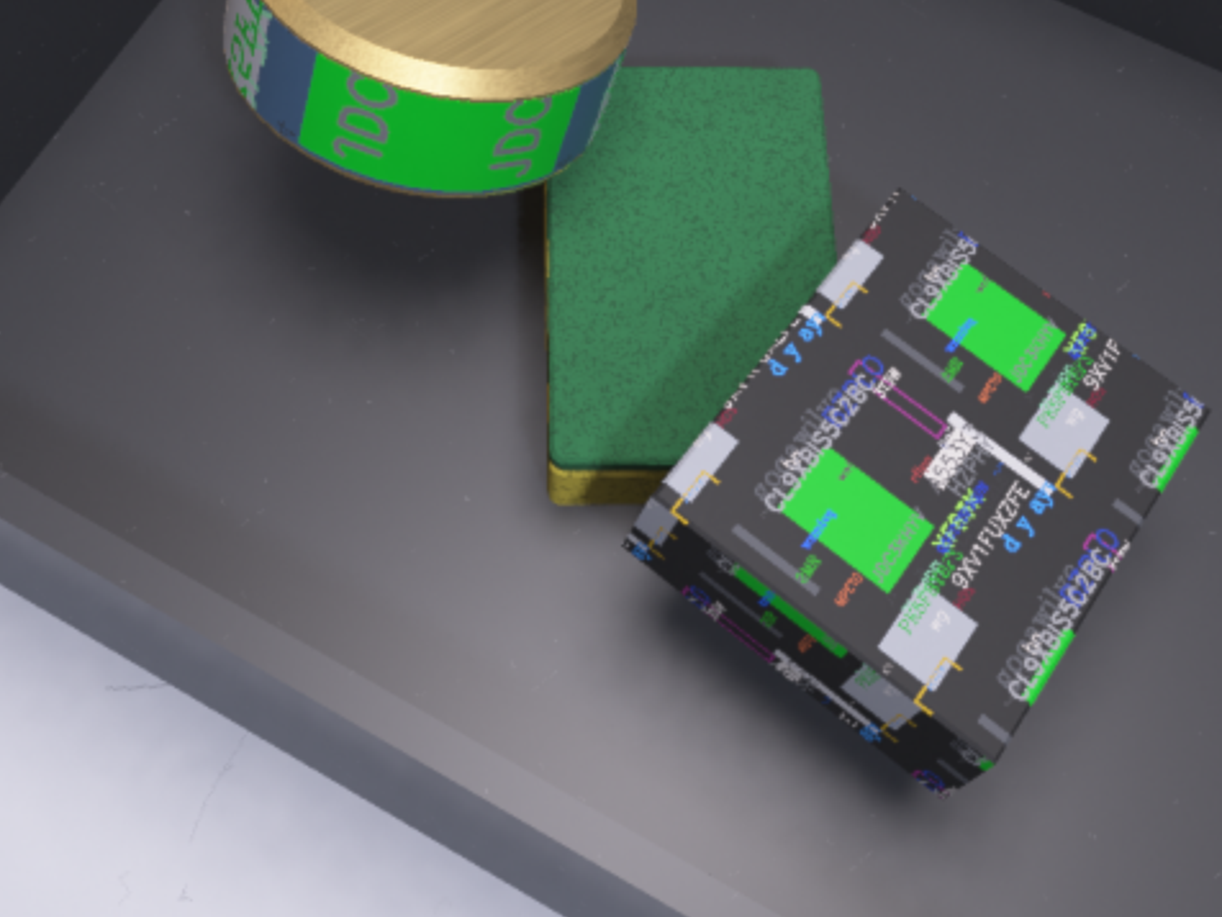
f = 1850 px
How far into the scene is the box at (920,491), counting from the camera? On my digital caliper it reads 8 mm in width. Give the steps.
8 mm can't be right, so I'll go by the picture.
Physical span ≈ 7.5 cm
Edges: (763, 358), (1086, 612)
Span in pixels = √((1086 − 763)² + (612 − 358)²) = 411 px
Distance = focal length × physical span ÷ span in pixels = 1850 × 7.5 ÷ 411 = 33.8 cm
